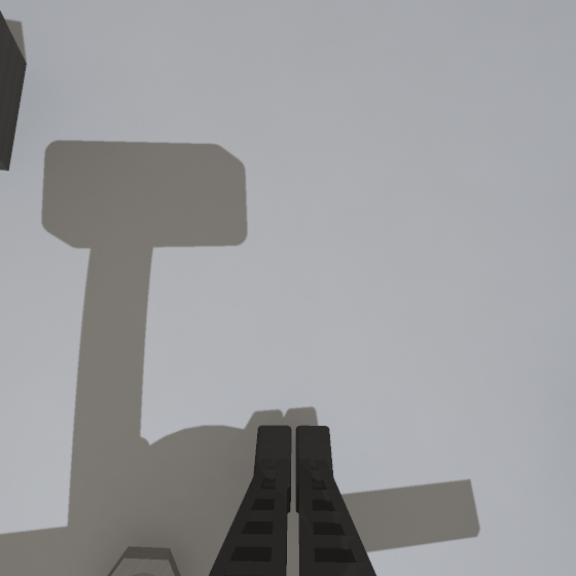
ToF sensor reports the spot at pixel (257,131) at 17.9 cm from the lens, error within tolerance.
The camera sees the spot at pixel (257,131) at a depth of 17.9 cm.
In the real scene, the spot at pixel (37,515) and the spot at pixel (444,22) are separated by 23.5 cm, point to point.
